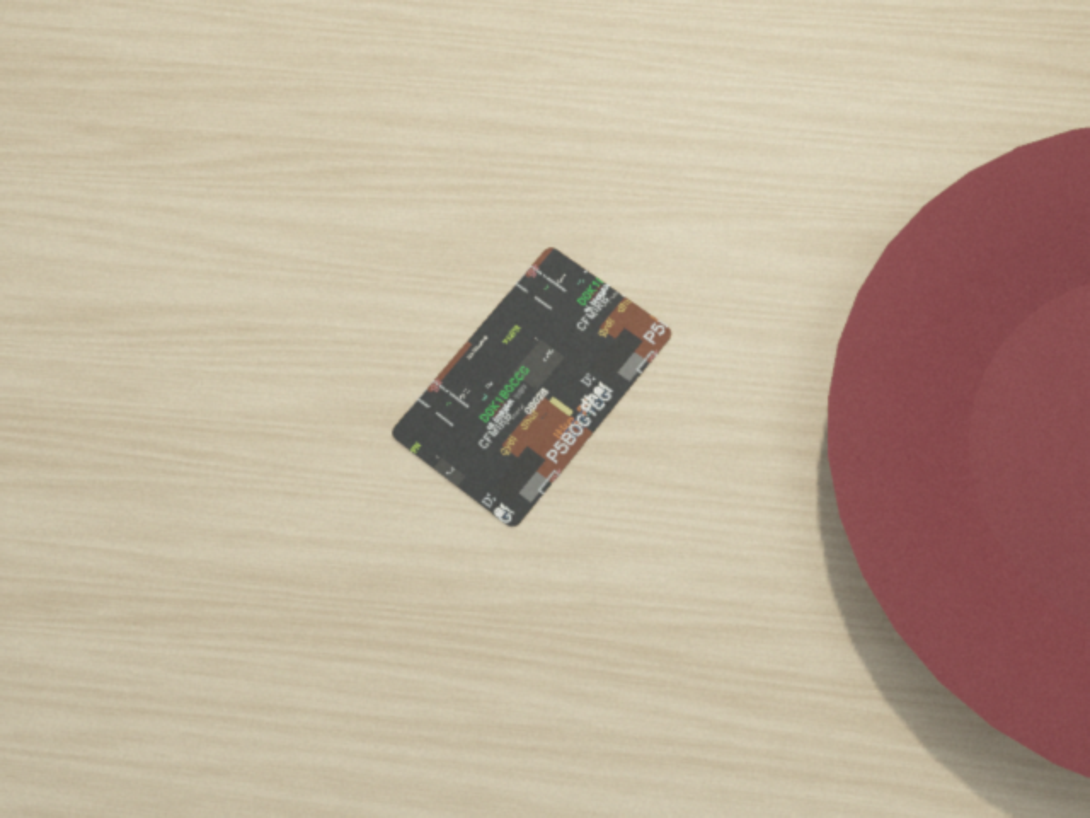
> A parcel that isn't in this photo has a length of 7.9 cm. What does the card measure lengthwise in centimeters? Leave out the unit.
8.5
